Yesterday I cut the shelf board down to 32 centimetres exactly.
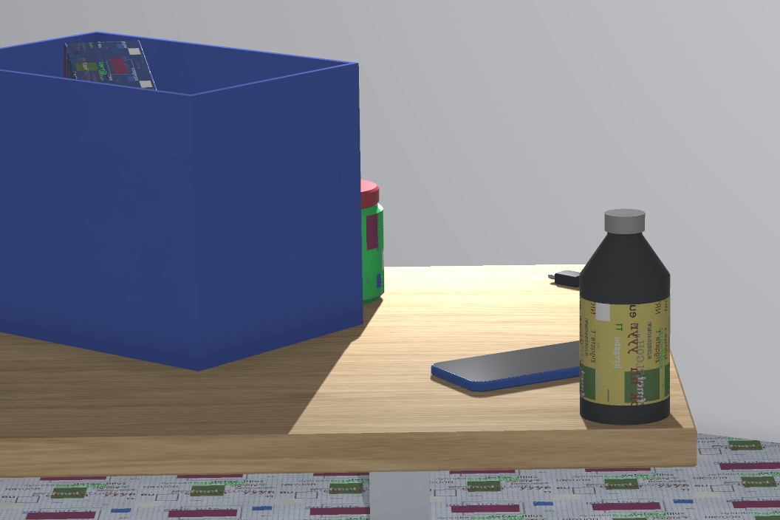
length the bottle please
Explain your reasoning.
Depth: about 255.3 cm
Endpoints: (624, 209), (624, 425)
Size in pixels = 425 - 209 = 216 px
Focal length: about 3460 px
True size = depth * size in pixels / focal length = 255.3 * 216 / 3460 = 15.9 cm
